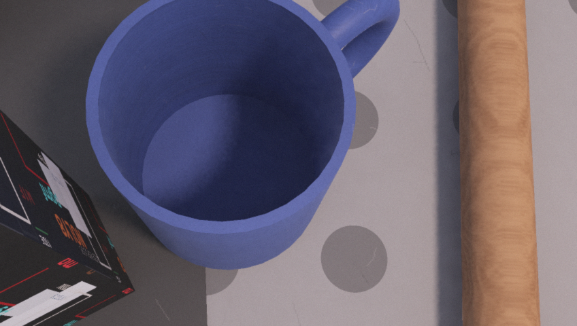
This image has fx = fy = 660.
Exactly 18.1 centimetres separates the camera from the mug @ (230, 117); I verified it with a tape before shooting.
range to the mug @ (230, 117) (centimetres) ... 18.1
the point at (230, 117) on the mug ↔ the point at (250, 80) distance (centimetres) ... 1.5
